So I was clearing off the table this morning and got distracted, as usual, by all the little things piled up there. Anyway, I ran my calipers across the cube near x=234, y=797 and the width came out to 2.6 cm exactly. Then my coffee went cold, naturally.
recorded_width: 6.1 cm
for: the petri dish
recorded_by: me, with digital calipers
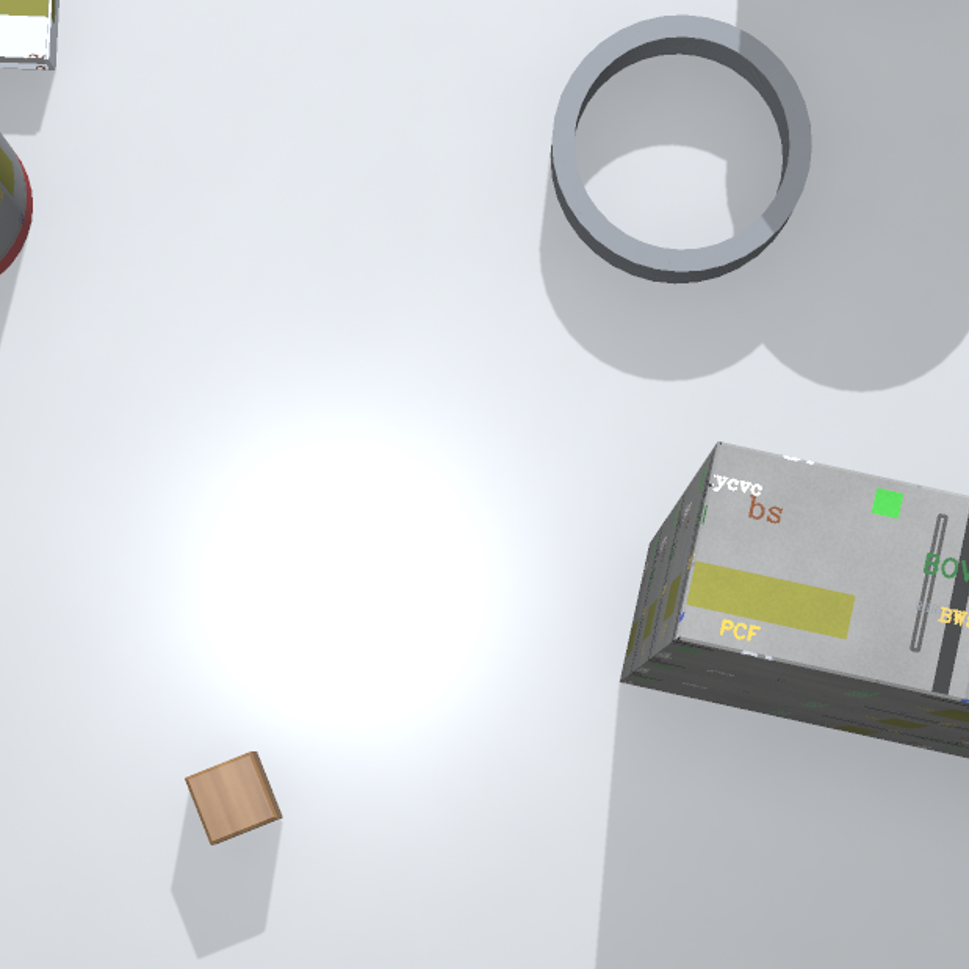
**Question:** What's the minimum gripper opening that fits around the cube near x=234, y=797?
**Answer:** 2.6 cm.

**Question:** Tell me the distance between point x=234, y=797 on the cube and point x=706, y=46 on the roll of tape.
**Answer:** 30.8 cm.

